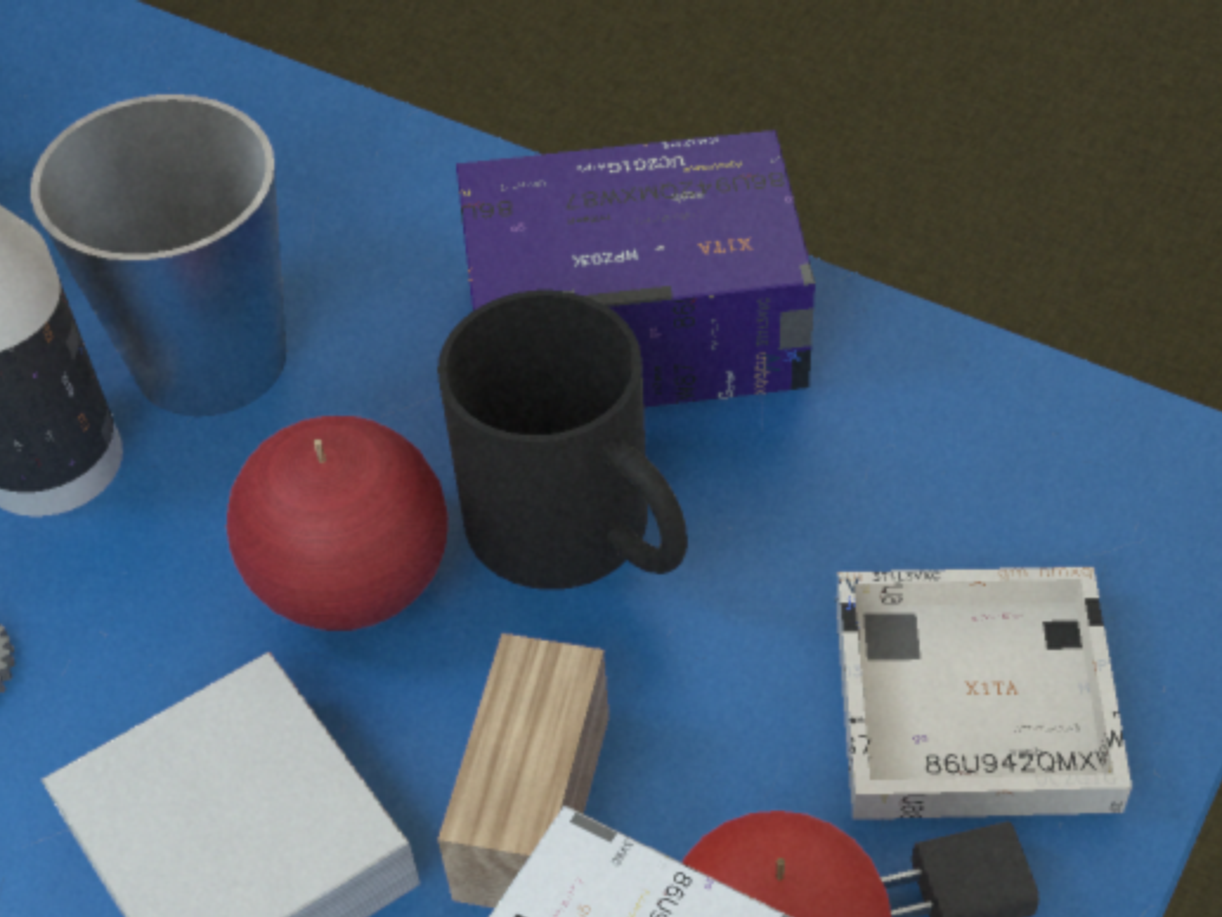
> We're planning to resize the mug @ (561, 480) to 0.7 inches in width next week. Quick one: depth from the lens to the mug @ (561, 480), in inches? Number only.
27.5
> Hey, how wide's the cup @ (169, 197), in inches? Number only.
3.2
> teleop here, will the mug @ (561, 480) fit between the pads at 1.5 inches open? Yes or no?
no
